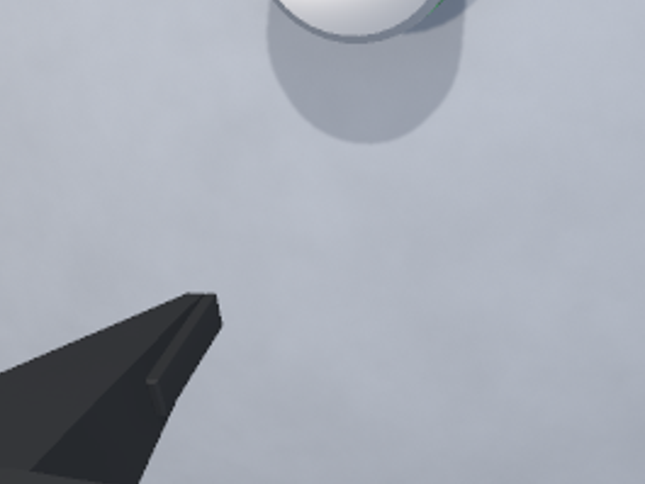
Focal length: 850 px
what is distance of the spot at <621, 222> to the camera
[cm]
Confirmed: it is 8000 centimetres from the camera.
About 36 centimetres, going by the photo. Is 8000 centimetres a typo?
